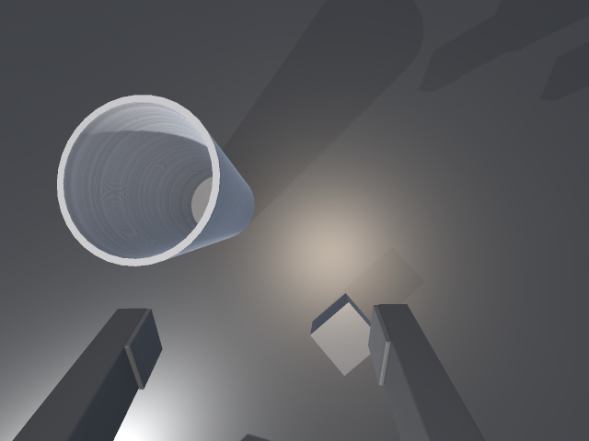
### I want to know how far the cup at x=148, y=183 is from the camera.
182 millimetres

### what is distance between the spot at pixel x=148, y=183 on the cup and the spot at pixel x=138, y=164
16 millimetres

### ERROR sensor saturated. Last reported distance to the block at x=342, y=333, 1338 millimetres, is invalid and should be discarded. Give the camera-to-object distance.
187 millimetres

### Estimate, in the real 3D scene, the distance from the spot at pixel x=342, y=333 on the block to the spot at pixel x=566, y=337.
151 millimetres

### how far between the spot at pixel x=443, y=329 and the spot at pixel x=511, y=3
235 millimetres

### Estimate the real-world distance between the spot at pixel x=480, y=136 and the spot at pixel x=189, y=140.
194 millimetres

